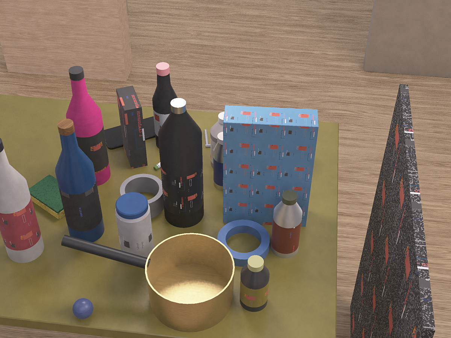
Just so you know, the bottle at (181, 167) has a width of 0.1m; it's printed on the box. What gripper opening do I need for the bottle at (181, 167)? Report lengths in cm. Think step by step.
Real span = 10.0 cm (from the question)
So the width is 10.0 cm.
